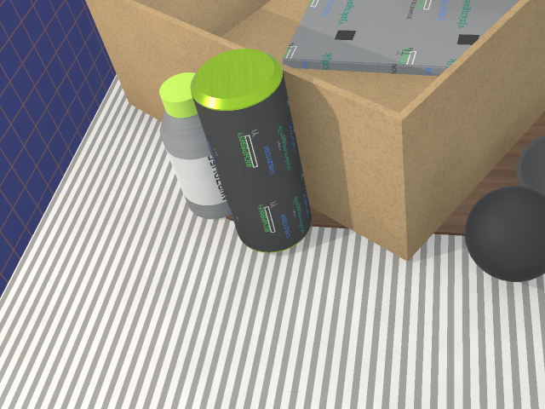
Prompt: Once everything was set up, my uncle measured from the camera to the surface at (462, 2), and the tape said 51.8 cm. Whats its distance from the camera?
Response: 51.8 cm

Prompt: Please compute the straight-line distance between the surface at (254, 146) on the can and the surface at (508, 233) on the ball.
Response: about 13.1 cm

